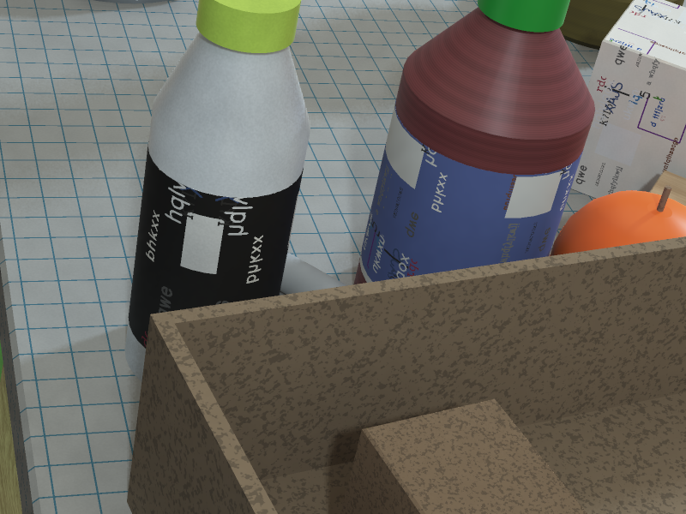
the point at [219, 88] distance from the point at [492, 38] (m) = 0.1
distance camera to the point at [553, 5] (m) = 0.46
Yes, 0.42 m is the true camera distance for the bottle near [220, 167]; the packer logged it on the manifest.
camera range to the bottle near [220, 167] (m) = 0.42
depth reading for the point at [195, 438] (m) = 0.37
